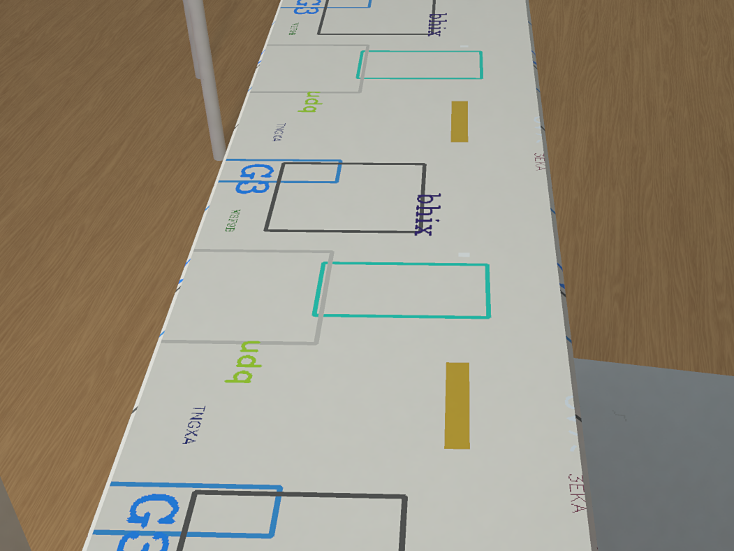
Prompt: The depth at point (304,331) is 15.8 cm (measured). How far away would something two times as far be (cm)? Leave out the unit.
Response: 31.6

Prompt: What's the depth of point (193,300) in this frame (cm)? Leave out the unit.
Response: 16.5

